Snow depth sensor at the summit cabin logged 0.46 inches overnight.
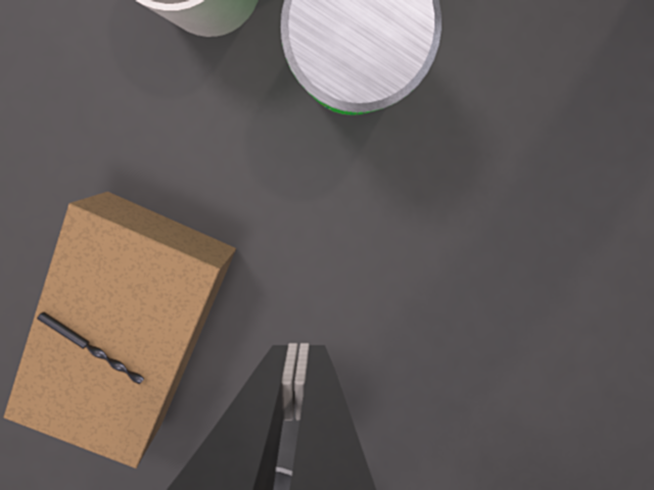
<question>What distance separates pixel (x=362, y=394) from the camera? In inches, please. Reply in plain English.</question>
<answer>Pixel (x=362, y=394) sits 14.9 inches from the camera.</answer>
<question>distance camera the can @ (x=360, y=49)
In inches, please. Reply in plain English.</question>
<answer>The depth of the can @ (x=360, y=49) is 8 inches.</answer>
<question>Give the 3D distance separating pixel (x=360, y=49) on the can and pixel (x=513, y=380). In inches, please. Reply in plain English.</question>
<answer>The 3D distance between pixel (x=360, y=49) on the can and pixel (x=513, y=380) comes to 11.7 inches.</answer>
